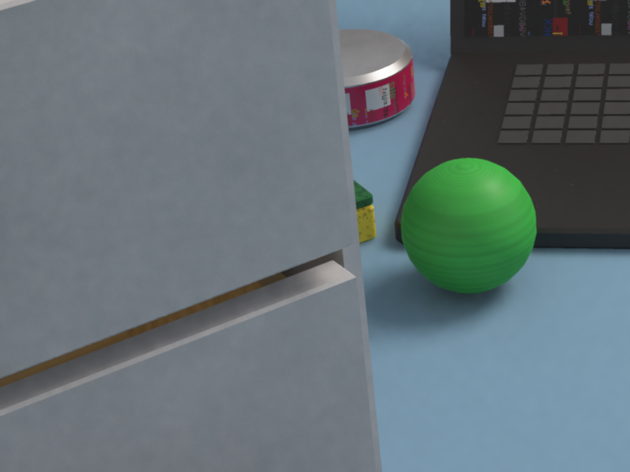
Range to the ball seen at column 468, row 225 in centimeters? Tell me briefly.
About 81.8 cm.
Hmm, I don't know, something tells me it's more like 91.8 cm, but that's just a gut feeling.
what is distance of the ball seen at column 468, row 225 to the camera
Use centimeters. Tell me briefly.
Its depth is about 81.8 cm.
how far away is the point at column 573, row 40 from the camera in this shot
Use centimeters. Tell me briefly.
The point at column 573, row 40 sits about 108.4 cm away.
